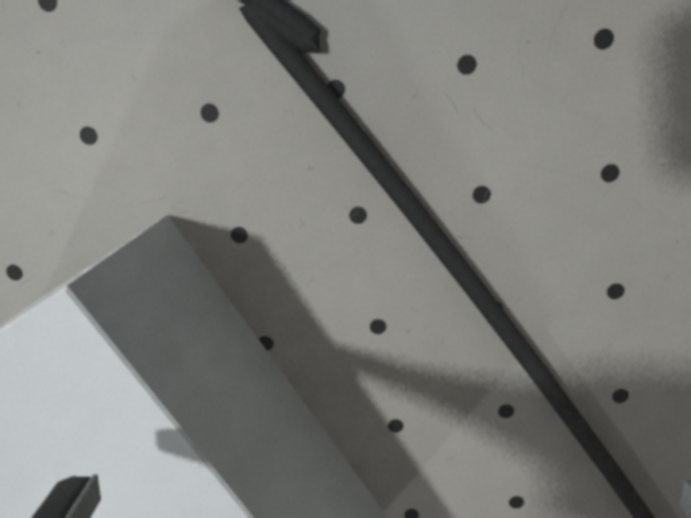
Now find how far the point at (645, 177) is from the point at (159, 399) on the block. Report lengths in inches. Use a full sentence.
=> Measured in 3D, the distance from the point at (159, 399) on the block to the point at (645, 177) is 5.3 inches.
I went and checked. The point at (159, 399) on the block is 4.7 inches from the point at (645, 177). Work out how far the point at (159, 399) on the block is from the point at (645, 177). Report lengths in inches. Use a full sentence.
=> The direct distance between the point at (159, 399) on the block and the point at (645, 177) works out to 4.7 inches.
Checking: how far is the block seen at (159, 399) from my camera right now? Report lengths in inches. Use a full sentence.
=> The block seen at (159, 399) has a depth from the camera of 4.1 inches.
